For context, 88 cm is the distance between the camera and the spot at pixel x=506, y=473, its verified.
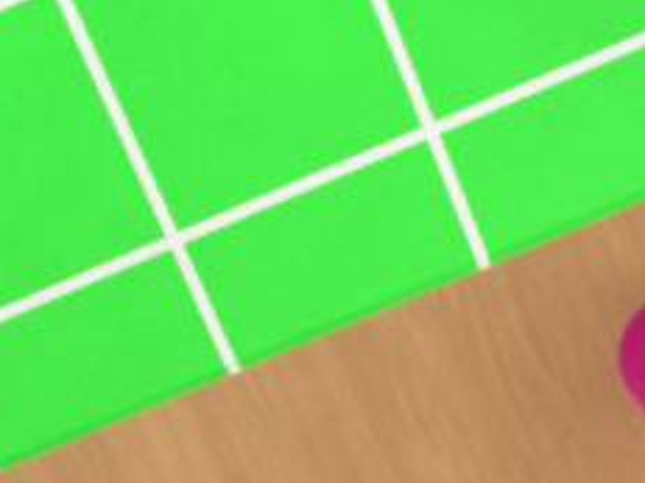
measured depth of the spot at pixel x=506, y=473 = 88 cm
